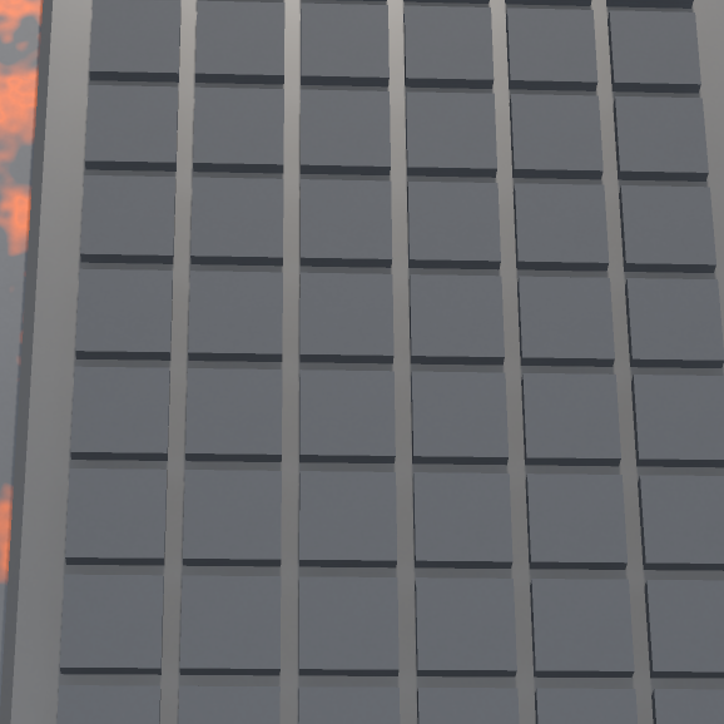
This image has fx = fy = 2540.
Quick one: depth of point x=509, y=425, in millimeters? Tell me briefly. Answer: Depth: 431 mm.
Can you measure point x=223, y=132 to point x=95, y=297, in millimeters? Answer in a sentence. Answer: My estimate is 40 mm.
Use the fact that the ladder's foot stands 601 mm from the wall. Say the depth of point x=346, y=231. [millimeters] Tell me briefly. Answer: About 444 mm from the camera.
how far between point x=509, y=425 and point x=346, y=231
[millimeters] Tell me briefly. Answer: Somewhere around 45 mm.
